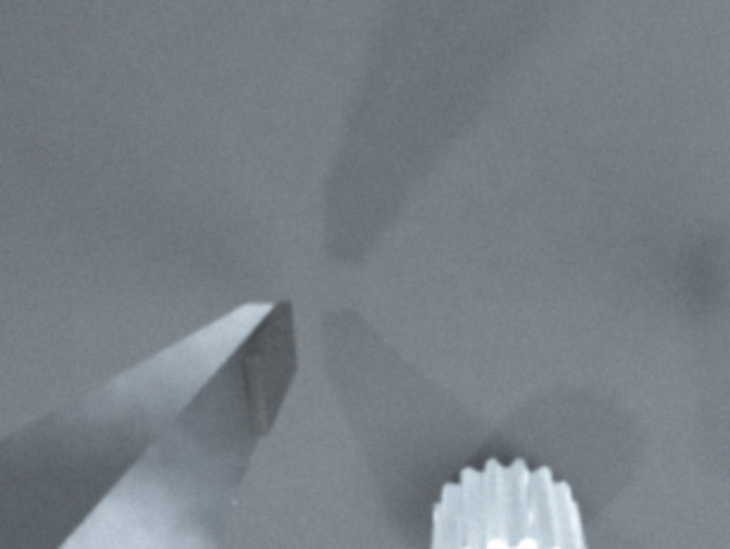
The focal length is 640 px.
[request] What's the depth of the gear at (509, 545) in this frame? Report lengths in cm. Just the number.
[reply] 10
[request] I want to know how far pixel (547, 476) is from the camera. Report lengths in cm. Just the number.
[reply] 11.3
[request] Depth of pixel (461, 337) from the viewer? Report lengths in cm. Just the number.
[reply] 10.8
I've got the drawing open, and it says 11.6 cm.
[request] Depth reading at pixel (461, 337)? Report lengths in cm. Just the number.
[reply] 11.6
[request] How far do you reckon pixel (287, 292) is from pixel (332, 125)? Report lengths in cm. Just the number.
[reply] 3.1
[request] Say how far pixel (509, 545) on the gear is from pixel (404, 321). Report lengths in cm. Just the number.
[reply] 4.2
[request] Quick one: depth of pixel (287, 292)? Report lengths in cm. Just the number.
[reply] 11.8
